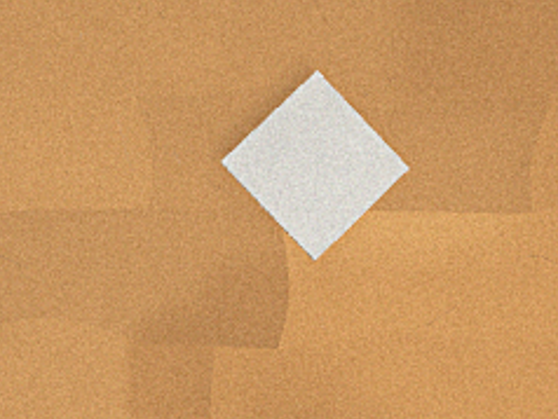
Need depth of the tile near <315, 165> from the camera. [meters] 0.272 m
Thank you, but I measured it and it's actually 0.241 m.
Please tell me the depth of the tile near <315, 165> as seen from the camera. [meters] 0.241 m
